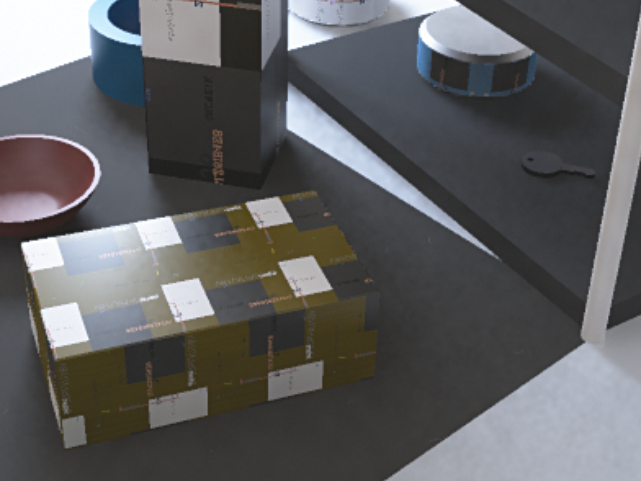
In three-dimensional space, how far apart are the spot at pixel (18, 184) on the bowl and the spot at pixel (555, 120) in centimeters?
That's roughly 35.5 cm.
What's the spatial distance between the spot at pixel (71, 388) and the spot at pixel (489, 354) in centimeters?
Looks like 22.6 cm.
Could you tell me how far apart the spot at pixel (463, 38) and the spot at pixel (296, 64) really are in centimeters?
~12.2 cm
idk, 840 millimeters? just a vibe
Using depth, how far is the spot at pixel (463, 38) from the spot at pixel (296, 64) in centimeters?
12.2 cm
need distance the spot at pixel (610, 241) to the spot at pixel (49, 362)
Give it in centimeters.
approx 28.9 cm
